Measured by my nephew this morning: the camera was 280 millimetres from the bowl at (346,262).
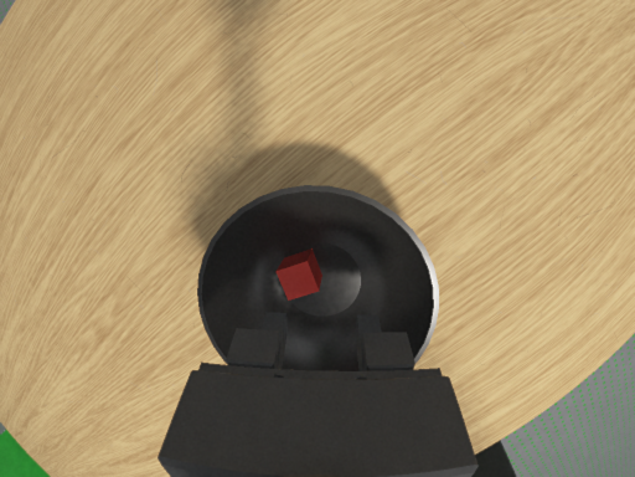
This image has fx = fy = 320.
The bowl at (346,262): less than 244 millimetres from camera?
Nope
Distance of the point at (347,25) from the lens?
236 millimetres
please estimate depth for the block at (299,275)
248 millimetres
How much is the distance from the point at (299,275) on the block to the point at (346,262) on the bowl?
51 millimetres
